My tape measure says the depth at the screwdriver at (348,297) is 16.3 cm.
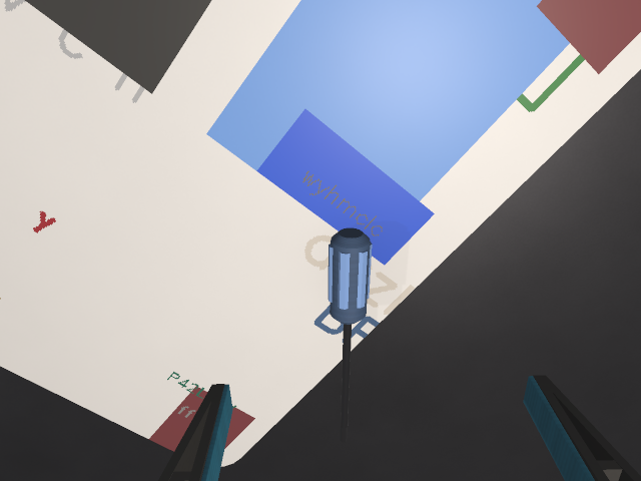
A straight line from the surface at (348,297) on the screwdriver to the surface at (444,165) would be 5.5 cm long.
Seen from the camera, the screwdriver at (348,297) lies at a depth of 16.3 cm.
